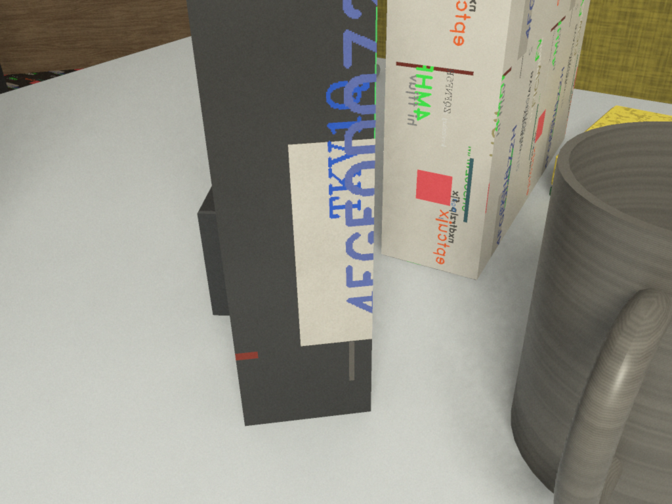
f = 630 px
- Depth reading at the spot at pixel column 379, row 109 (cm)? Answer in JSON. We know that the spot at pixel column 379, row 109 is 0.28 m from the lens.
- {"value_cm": 28}
